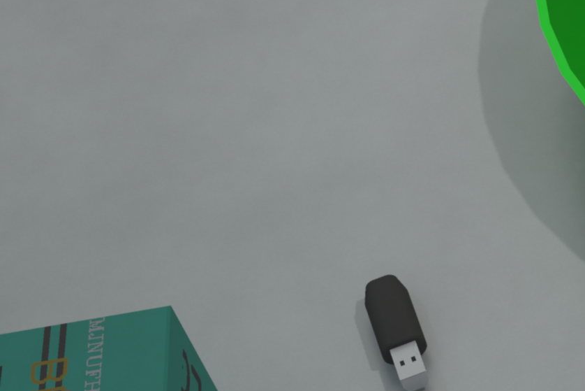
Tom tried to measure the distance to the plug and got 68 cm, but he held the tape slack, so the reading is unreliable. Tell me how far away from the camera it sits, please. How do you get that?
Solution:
True size ≈ 1.3 cm
Endpoints: (377, 341), (420, 325)
Size in the image = √((420 − 377)² + (341 − 325)²) = 46 px
Focal length ≈ 2060 px
Distance = focal length × true size ÷ size in the image = 2060 × 1.3 ÷ 46 = 58.2 cm
